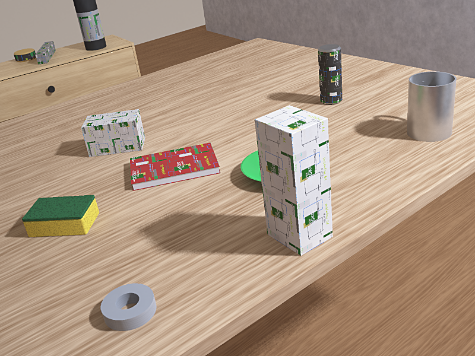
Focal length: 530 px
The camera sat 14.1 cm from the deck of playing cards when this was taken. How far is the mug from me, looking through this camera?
100.2 cm

